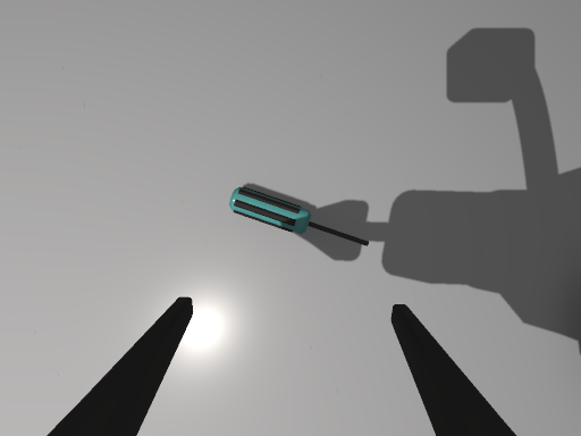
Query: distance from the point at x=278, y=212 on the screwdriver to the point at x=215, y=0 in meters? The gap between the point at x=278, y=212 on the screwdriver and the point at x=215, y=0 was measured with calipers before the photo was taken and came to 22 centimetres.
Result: 0.22 m
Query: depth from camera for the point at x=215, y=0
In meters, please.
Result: 0.3 m
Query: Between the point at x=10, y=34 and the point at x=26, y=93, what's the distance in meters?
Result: 0.063 m
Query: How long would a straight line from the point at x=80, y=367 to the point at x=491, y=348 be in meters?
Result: 0.364 m
